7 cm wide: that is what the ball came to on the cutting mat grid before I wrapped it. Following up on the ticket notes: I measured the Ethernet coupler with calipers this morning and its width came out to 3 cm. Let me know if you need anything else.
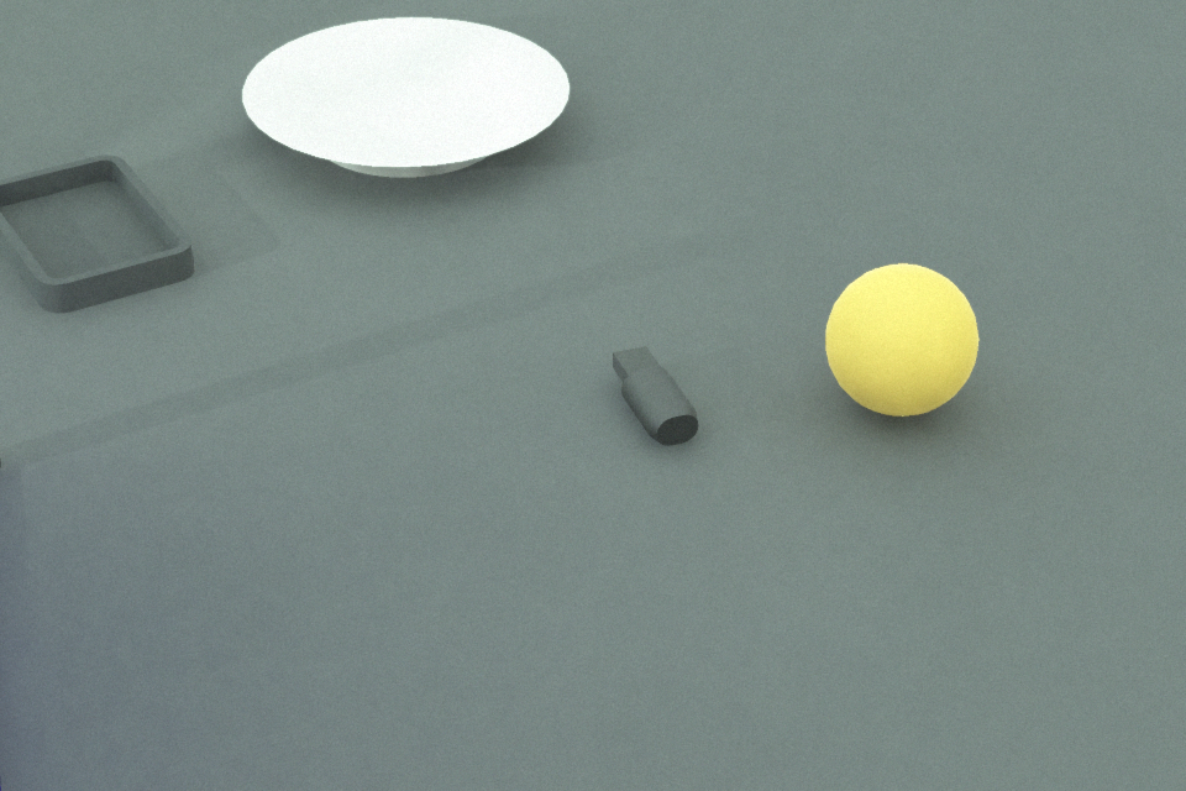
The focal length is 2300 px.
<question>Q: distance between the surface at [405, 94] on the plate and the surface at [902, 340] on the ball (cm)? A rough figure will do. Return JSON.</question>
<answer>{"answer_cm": 42}</answer>
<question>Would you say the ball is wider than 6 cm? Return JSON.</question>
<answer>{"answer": true}</answer>
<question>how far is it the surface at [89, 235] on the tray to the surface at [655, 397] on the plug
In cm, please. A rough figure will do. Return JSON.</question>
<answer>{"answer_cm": 34}</answer>
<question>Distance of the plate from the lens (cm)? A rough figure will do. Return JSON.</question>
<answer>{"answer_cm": 135}</answer>
